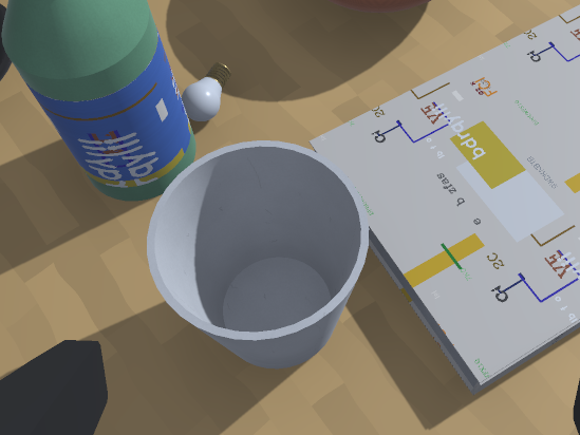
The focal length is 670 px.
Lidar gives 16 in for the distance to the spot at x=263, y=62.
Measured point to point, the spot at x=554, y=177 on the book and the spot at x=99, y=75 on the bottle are 9 in apart.
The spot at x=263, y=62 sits 16 in from the camera.
